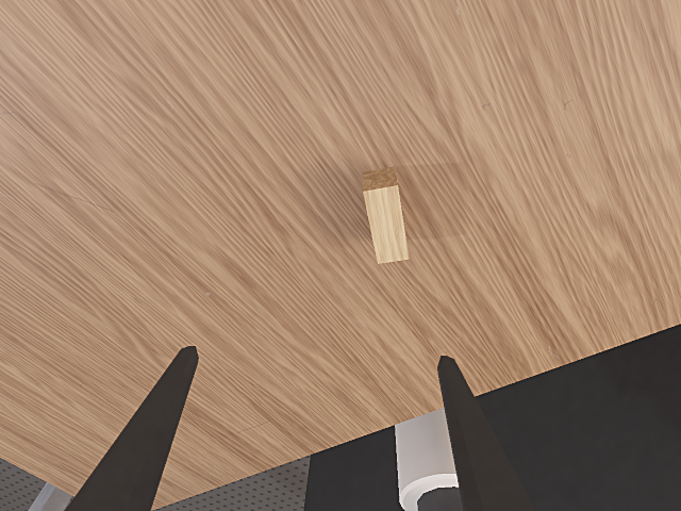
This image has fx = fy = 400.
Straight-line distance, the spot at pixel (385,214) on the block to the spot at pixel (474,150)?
2.3 inches
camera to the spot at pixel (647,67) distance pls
7.2 inches
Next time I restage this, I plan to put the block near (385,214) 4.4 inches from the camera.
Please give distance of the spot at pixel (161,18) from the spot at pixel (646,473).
25.9 inches
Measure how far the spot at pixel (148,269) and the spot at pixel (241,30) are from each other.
6.3 inches
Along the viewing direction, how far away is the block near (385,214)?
8 inches
